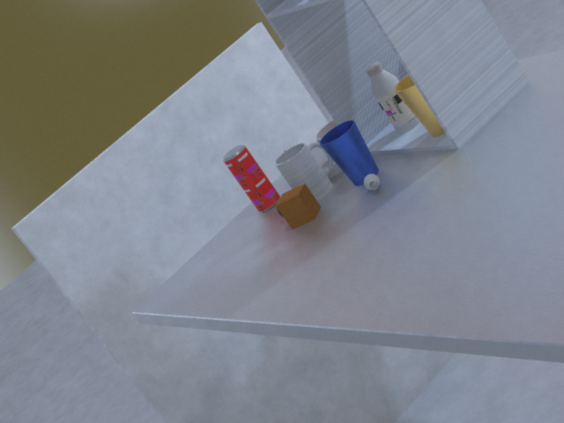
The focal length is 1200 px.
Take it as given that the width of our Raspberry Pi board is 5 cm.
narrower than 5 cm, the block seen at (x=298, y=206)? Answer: No.
